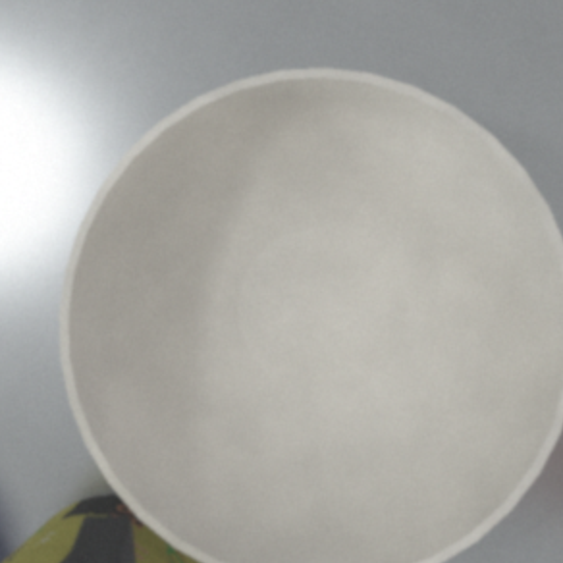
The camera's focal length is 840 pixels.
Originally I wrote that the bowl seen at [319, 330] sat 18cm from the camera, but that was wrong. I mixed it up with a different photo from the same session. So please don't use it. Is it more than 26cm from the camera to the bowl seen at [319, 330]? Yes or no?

yes

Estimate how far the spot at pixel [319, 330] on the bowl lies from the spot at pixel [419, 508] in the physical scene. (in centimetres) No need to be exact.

7

